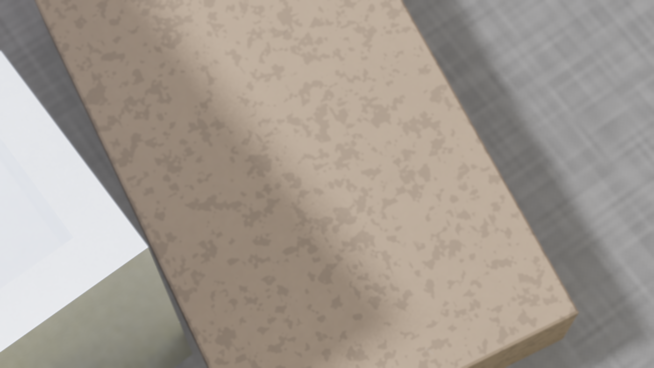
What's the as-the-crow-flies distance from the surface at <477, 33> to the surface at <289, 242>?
11.4 centimetres
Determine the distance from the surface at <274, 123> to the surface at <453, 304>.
8.1 centimetres
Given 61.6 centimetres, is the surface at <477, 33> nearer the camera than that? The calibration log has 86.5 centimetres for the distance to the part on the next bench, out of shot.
yes
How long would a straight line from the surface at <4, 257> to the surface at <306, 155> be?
10.8 centimetres
